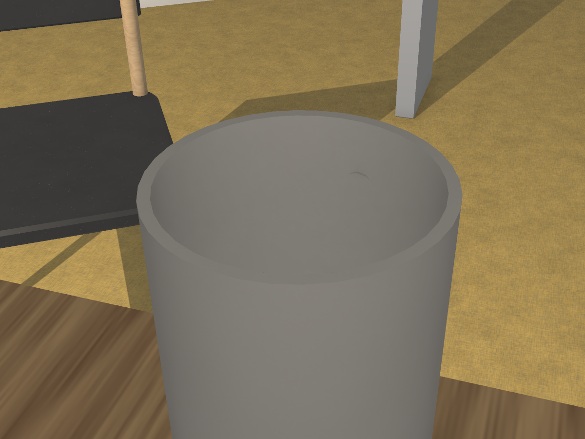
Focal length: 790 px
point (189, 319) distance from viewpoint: 164 millimeters
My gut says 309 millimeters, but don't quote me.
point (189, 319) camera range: 164 millimeters
